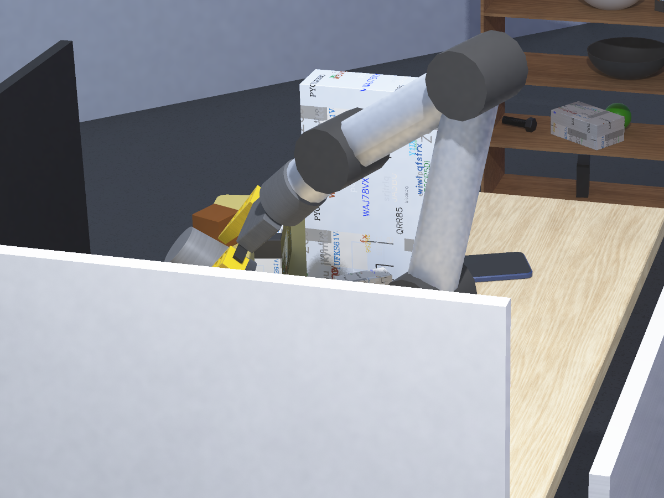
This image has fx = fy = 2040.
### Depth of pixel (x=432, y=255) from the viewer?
Looks like 225 centimeters.

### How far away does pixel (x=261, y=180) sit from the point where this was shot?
I'd estimate 511 centimeters.

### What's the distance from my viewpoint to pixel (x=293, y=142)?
Around 535 centimeters.

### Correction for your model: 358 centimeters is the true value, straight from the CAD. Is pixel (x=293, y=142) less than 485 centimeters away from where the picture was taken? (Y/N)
Y

